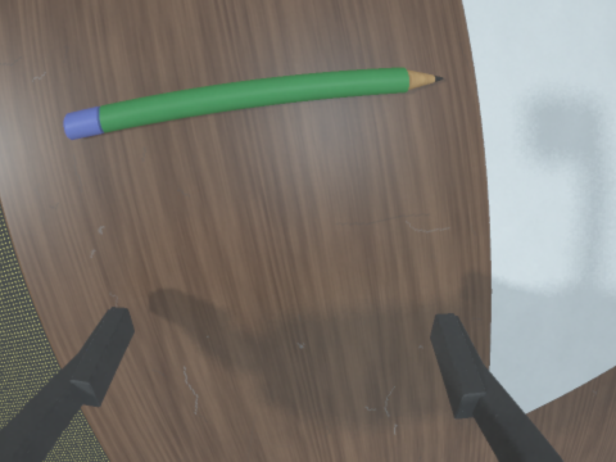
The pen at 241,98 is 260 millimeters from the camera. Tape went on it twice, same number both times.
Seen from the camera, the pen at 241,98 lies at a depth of 260 millimeters.
